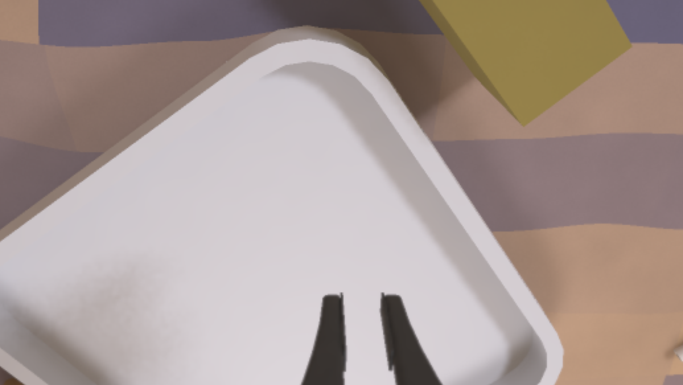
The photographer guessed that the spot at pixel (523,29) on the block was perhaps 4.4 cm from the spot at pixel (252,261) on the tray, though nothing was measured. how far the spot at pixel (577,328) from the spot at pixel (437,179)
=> 11.9 cm
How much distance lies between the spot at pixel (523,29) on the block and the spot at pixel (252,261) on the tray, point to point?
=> 13.7 cm
